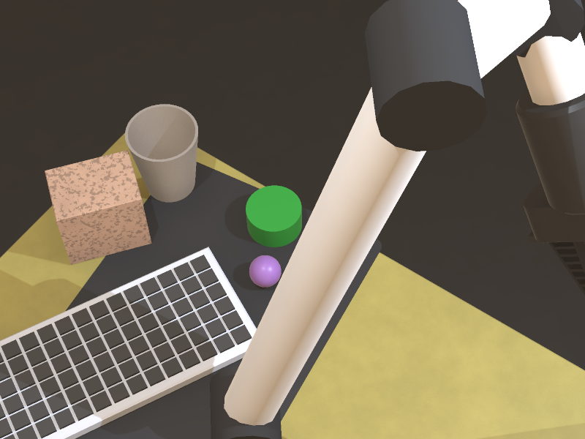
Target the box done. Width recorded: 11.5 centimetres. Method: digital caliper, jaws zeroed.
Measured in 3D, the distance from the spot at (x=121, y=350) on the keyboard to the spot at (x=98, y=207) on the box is 19.4 centimetres.
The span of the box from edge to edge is 11.5 centimetres.
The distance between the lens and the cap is 161.8 centimetres.
